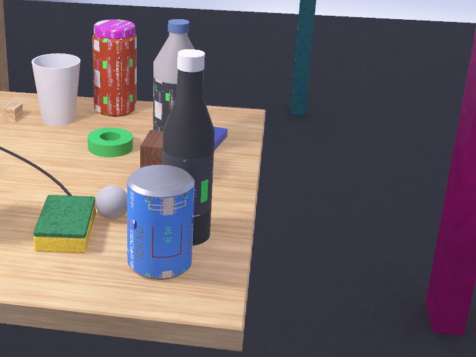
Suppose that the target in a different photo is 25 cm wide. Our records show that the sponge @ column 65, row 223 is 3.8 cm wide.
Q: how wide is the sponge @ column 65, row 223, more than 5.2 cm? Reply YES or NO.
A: NO.
